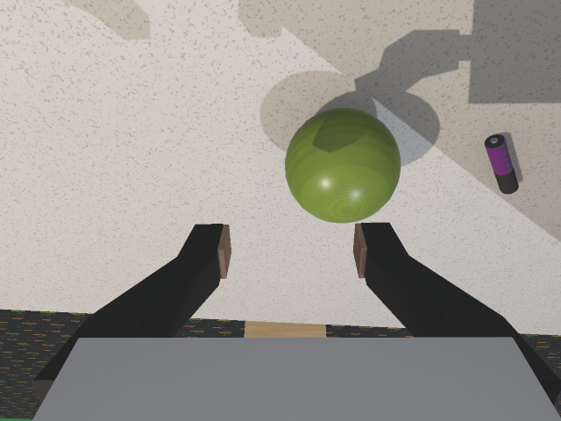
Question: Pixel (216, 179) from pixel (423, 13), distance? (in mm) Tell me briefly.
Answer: Somewhere around 148 millimetres.

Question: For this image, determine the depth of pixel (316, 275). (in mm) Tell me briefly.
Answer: Roughly 358 millimetres from the viewpoint.

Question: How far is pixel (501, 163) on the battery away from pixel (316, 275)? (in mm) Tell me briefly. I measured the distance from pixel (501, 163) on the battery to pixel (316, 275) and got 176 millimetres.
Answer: 176 millimetres

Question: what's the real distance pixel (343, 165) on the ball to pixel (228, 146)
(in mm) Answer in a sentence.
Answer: It comes to 86 millimetres.

